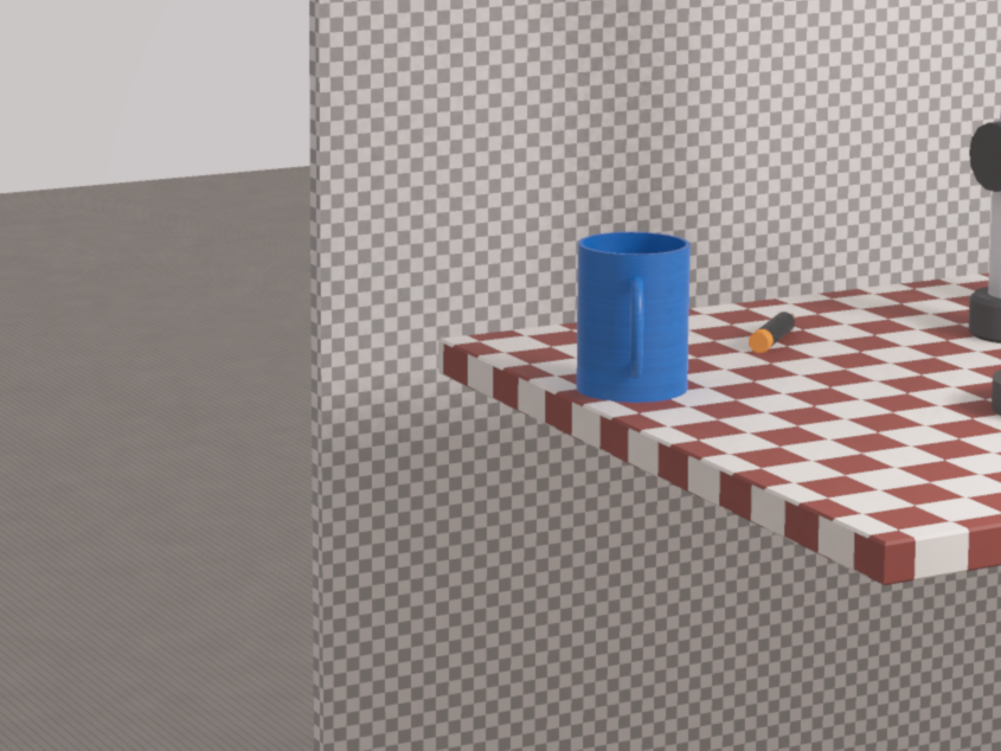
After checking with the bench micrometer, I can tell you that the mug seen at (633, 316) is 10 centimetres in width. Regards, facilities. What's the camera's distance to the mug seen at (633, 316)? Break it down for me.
Real size ≈ 10.0 cm (as stated)
Endpoints: (578, 316), (689, 318)
Size in the image = √((689 - 578)² + (318 - 316)²) = 111 px
Focal length ≈ 3470 px
Distance = focal length × real size / size in the image = 3470 × 10.0 / 111 = 312.6 cm
